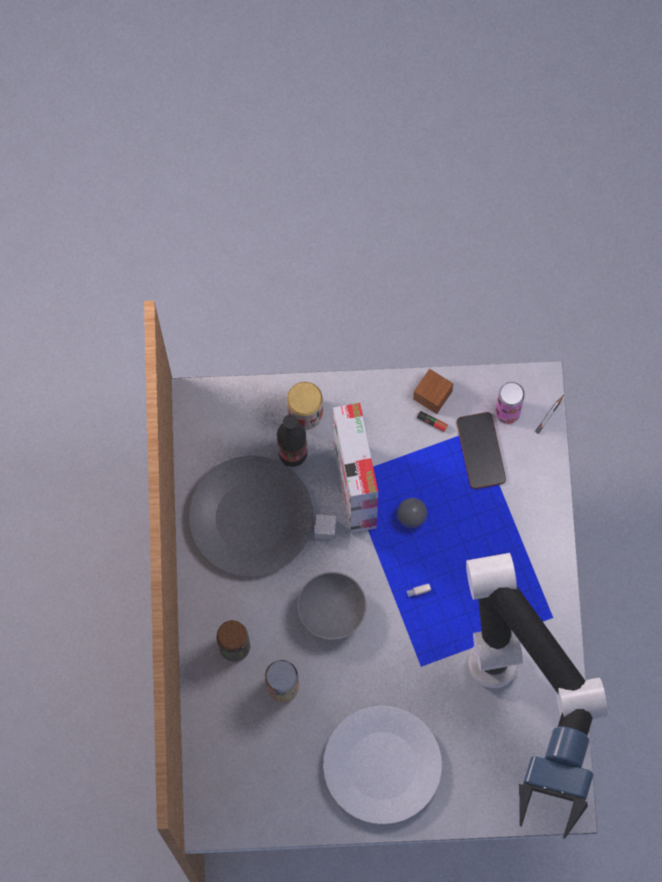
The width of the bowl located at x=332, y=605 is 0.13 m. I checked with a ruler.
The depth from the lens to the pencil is 4.75 m.
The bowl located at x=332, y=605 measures 0.13 m across.
